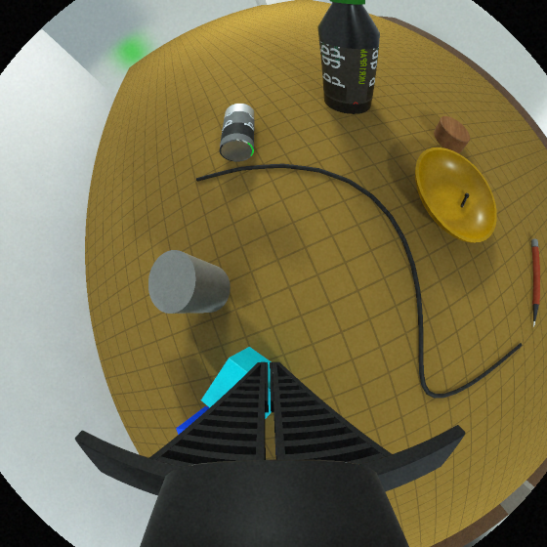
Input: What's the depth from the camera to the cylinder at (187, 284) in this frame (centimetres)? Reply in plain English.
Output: It's about 12.2 cm away.
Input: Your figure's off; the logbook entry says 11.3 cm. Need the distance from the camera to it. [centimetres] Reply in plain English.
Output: From what you told me, 11.3 cm.
